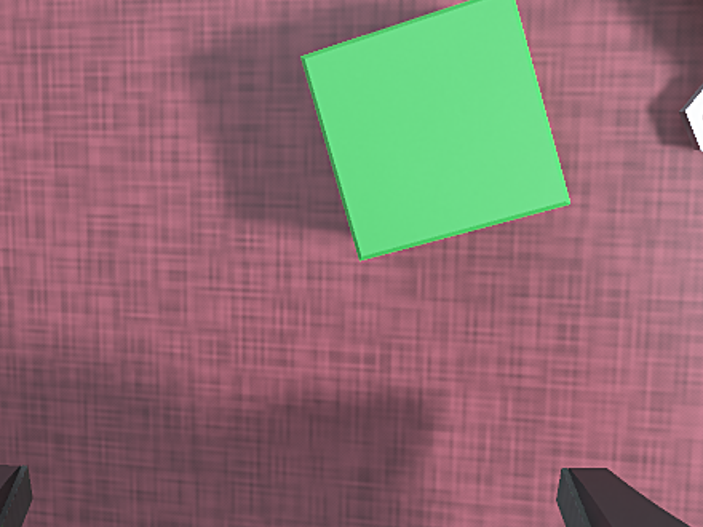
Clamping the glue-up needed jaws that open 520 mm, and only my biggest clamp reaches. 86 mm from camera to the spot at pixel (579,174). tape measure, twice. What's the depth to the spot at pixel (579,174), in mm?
86 mm
